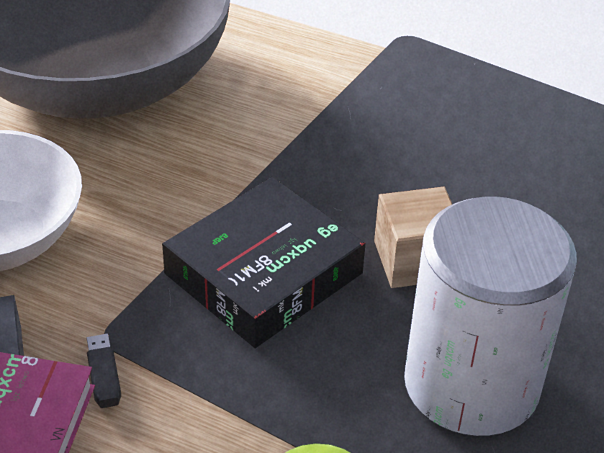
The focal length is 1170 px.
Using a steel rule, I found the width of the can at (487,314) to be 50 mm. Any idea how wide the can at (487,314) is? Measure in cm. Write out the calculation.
Real size ~ 5.0 cm (from the question)
So the width is 5.0 cm.
